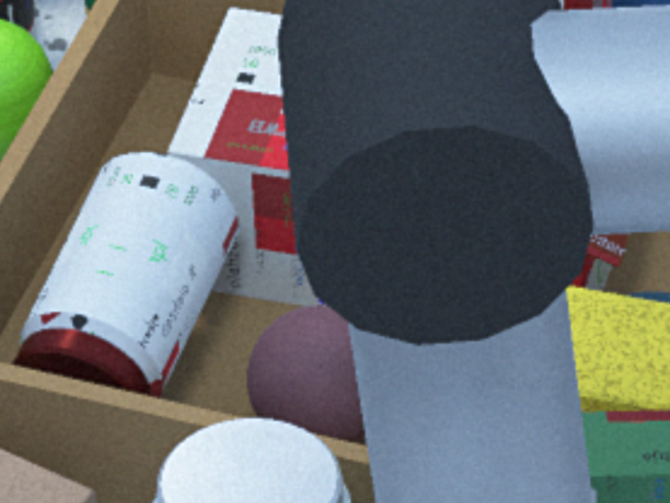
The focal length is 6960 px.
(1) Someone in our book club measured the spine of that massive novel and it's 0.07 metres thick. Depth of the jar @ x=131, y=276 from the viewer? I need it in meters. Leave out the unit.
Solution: 3.13
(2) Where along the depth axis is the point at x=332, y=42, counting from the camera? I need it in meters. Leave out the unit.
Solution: 2.58
